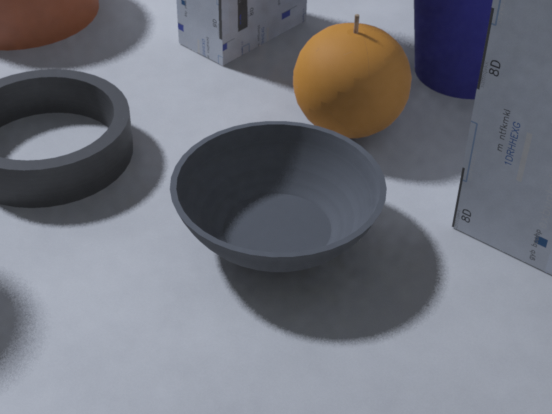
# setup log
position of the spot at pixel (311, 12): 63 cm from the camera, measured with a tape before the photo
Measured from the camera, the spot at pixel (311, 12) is 63 cm away.
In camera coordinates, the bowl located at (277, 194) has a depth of 47.6 cm.
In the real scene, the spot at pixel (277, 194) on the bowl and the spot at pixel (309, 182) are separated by 1.7 cm, point to point.
